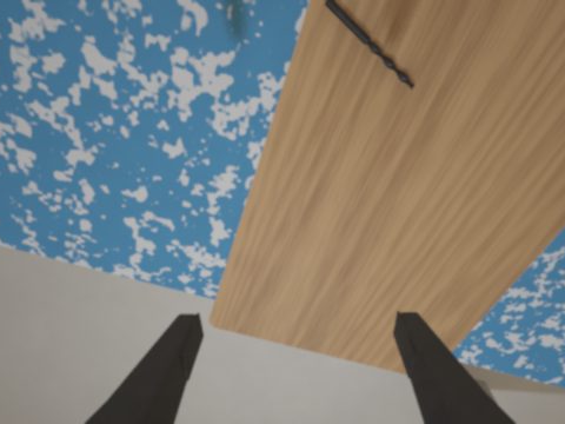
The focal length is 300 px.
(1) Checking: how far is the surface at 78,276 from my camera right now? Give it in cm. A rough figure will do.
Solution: 119 cm.
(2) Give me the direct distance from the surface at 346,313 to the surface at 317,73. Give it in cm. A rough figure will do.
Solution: 20 cm.
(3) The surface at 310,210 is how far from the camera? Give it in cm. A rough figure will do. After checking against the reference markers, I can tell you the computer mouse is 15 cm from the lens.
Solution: 23 cm.
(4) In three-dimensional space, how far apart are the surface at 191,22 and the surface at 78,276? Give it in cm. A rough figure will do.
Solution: 129 cm.
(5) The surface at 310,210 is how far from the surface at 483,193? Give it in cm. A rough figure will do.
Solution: 13 cm.
